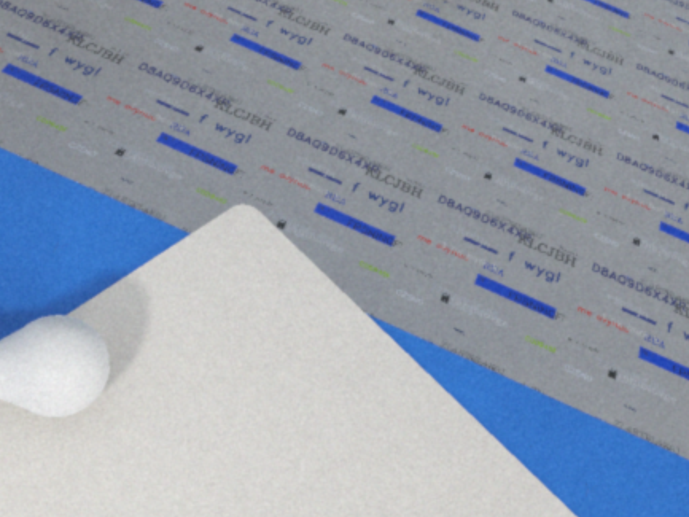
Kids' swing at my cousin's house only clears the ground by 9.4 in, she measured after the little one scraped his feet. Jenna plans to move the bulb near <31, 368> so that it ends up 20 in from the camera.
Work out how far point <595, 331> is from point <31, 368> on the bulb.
59.3 in
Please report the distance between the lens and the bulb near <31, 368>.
14.6 in
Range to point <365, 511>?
16.5 in
